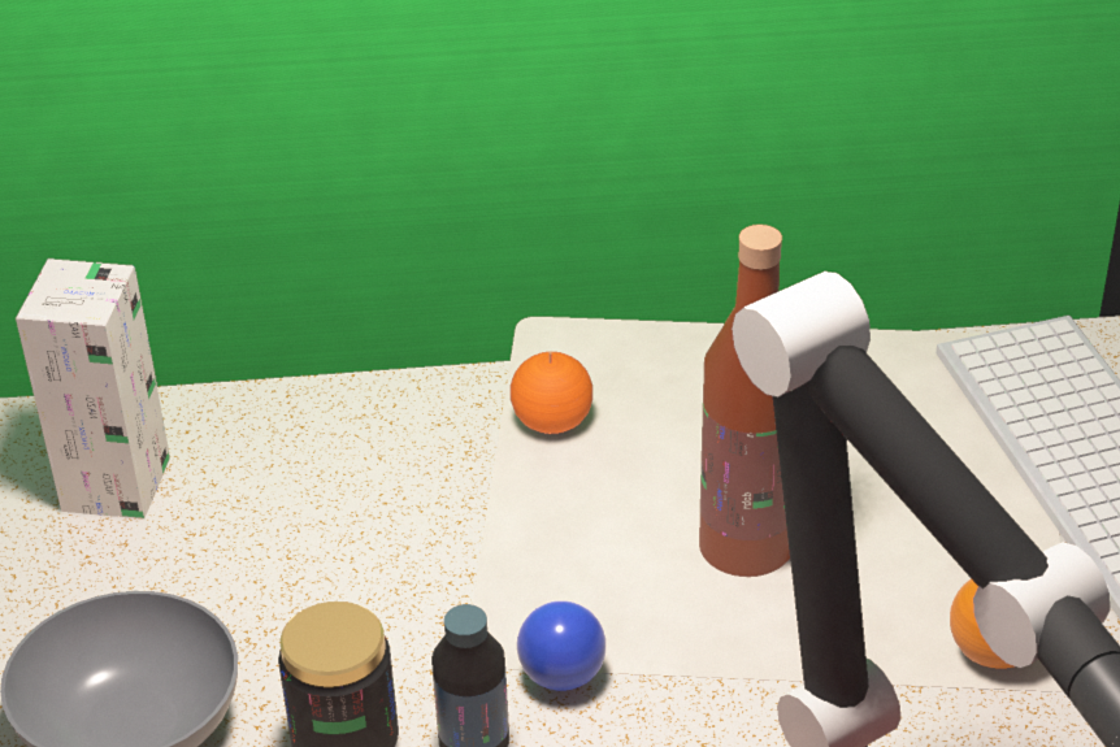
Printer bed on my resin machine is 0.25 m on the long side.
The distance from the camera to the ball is 1.6 m.
